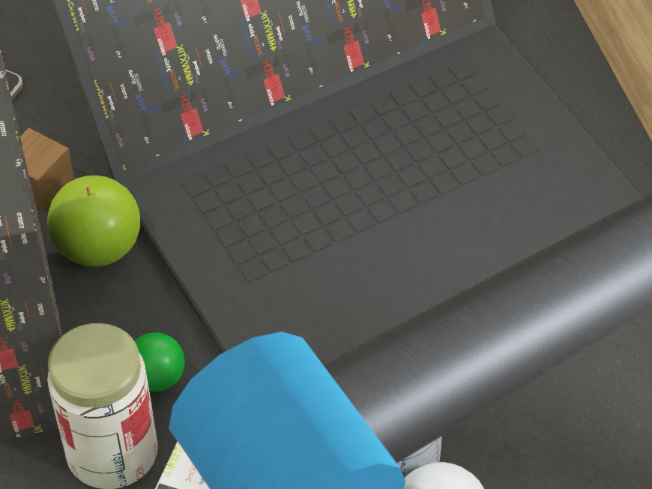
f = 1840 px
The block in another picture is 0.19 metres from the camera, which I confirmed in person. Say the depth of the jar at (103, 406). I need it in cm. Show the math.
Physical span ≈ 6.3 cm
Edges: (55, 413), (149, 398)
Apparent span = √((149 − 55)² + (413 − 398)²) = 95 px
Depth = focal length × physical span ÷ apparent span = 1840 × 6.3 ÷ 95 = 122.0 cm
